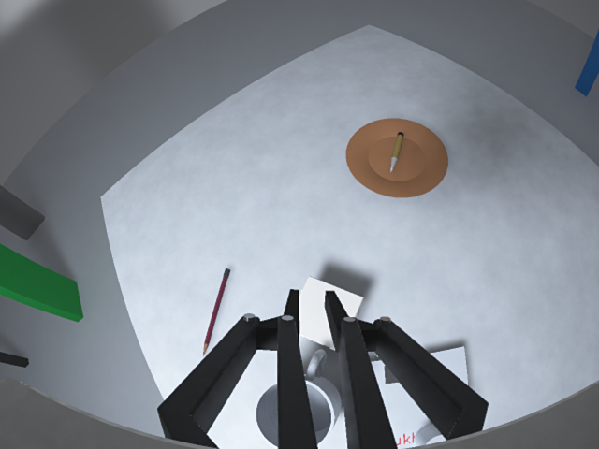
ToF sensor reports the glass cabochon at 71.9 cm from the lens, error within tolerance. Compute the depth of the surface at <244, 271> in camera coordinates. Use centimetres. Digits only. 44.1
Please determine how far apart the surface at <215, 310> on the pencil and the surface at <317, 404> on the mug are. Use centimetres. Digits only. 20.5
